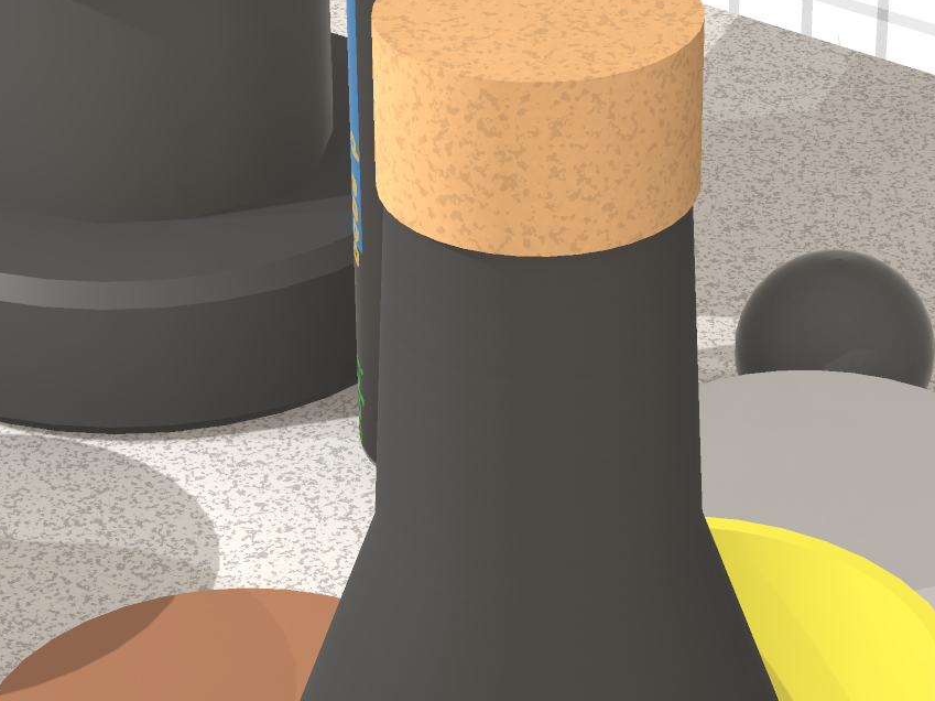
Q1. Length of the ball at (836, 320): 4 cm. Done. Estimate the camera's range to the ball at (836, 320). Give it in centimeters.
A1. about 72.2 cm

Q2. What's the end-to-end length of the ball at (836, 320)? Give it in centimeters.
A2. 4 cm

